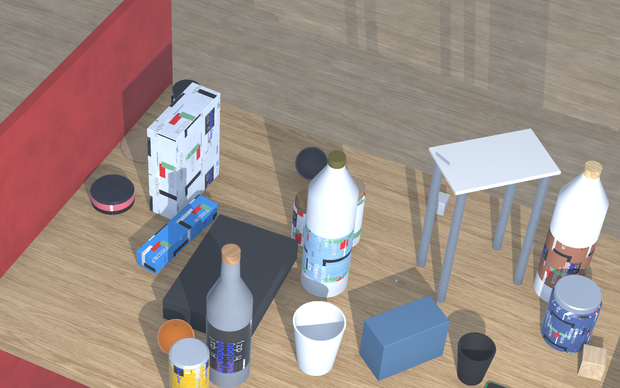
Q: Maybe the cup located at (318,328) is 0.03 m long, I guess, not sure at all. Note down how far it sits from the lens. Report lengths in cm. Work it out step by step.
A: Real size ~ 12.8 cm
Edges: (319, 301), (319, 375)
Apparent size = 375 - 301 = 74 px
Focal length ~ 1250 px
Depth = focal length * real size / apparent size = 1250 * 12.8 / 74 = 216.2 cm
